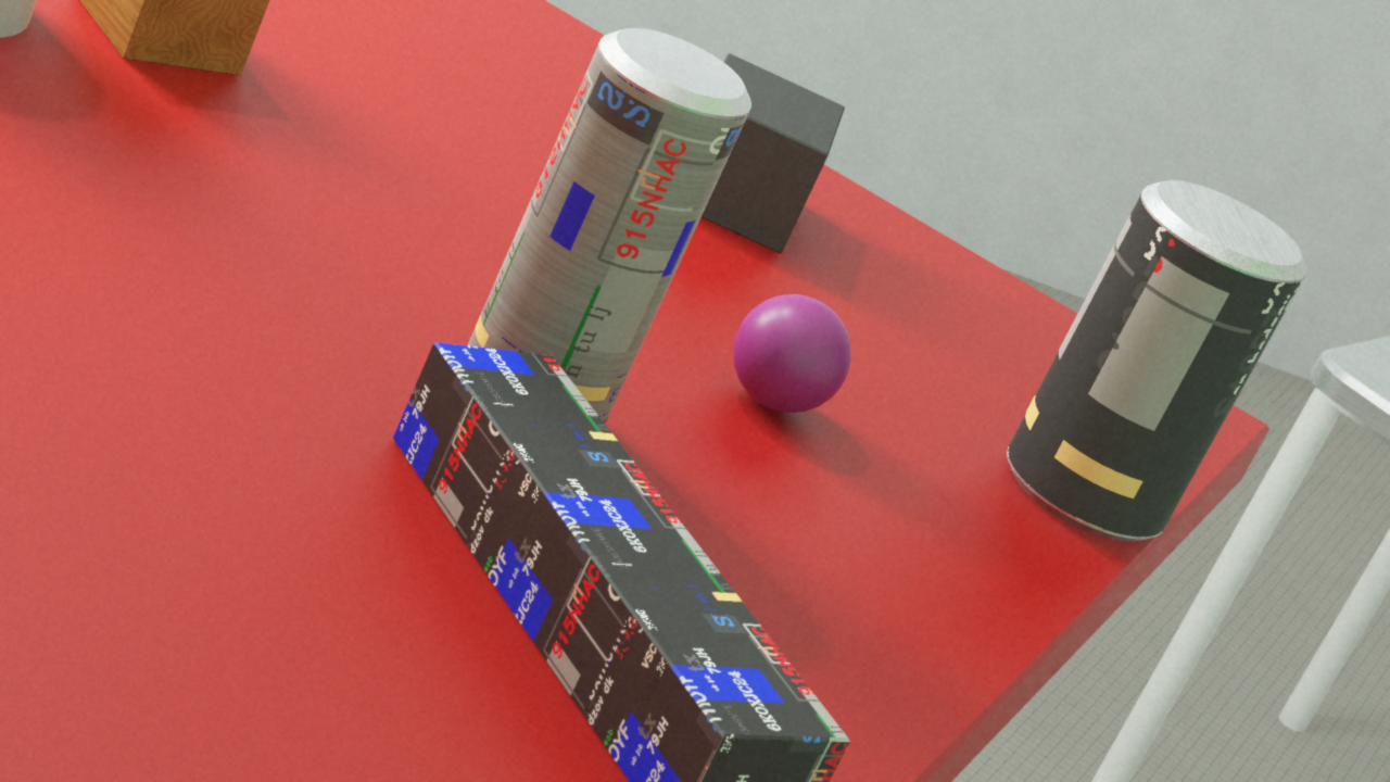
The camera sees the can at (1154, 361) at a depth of 45 inches.
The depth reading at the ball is 45 inches.
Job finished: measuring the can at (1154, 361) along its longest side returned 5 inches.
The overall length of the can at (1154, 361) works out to 5 inches.
